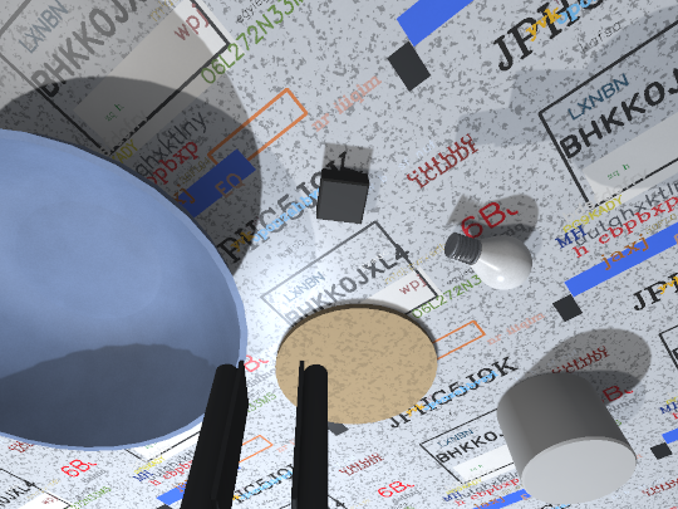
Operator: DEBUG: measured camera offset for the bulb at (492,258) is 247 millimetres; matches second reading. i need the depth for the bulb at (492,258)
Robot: The distance from the camera to the bulb at (492,258) is 247 millimetres.
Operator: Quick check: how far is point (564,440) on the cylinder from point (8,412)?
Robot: A straight line from point (564,440) on the cylinder to point (8,412) would be 326 millimetres long.
